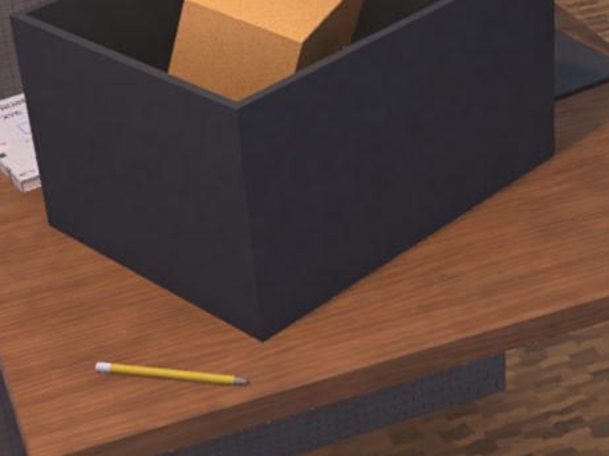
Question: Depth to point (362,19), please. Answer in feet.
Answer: 5.3

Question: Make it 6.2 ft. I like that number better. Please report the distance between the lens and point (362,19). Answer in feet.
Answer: 5.3

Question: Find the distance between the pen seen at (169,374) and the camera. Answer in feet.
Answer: 4.1

